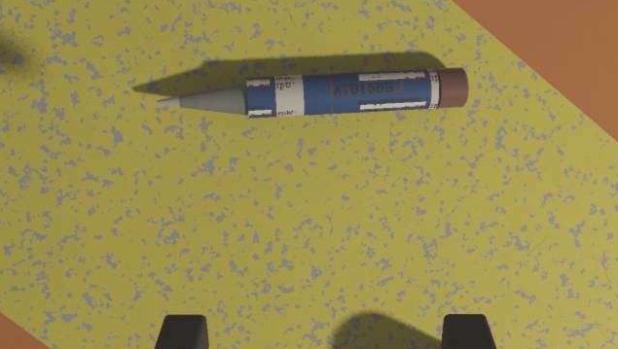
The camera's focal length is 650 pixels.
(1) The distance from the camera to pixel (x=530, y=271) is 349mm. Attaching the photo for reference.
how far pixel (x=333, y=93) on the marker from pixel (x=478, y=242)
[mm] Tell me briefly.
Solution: A straight line from pixel (x=333, y=93) on the marker to pixel (x=478, y=242) would be 113mm long.
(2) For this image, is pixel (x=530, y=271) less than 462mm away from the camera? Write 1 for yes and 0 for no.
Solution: 1
